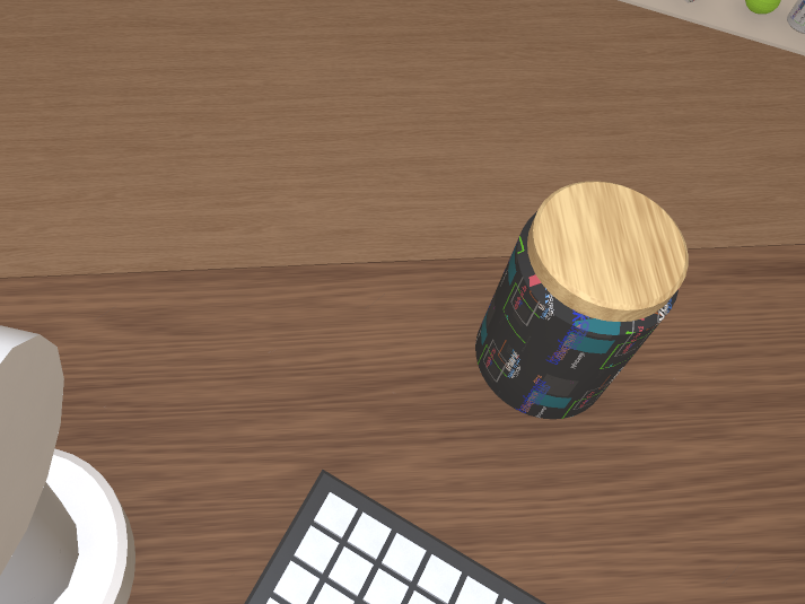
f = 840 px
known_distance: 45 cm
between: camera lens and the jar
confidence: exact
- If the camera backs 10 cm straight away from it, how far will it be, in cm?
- 55 cm
